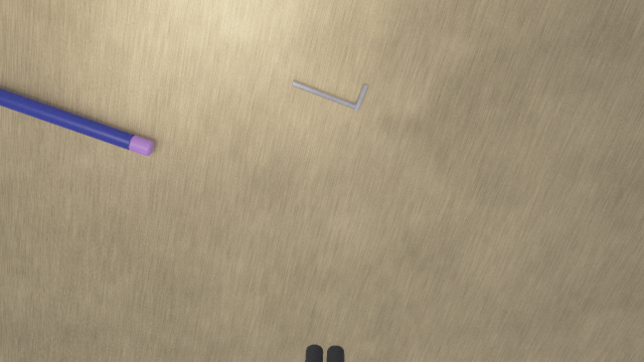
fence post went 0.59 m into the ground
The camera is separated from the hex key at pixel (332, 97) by 0.3 m.
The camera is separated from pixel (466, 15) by 0.29 m.
